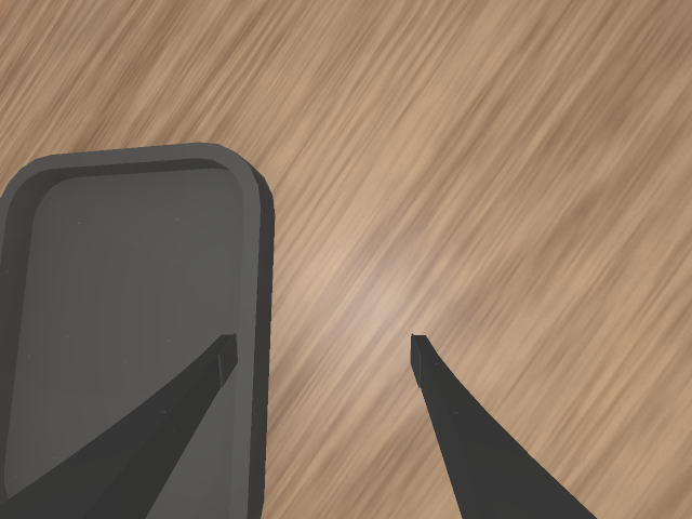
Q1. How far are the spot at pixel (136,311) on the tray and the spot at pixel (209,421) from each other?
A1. 67 mm

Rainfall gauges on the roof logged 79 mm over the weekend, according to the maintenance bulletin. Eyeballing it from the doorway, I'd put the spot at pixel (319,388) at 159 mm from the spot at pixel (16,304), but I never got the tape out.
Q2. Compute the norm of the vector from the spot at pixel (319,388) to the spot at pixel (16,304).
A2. 175 mm

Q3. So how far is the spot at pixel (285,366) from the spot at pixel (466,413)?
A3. 99 mm

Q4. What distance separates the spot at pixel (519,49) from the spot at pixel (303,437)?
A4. 201 mm

